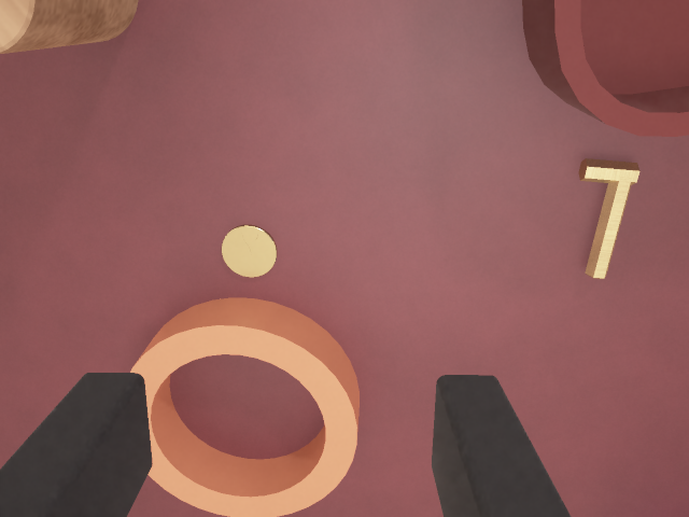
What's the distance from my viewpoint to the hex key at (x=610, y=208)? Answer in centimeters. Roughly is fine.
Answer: About 22 cm
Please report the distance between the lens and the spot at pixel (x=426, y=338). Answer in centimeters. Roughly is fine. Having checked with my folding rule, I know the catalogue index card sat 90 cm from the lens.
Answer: About 25 cm
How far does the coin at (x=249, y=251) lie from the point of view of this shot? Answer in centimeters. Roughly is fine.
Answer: About 24 cm
